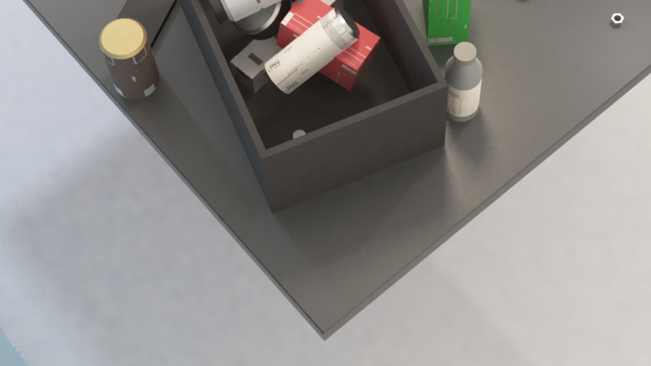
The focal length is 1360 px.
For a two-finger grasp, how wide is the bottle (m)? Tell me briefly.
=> 0.05 m
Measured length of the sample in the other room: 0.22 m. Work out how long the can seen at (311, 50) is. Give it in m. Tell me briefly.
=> 0.14 m, roughly.
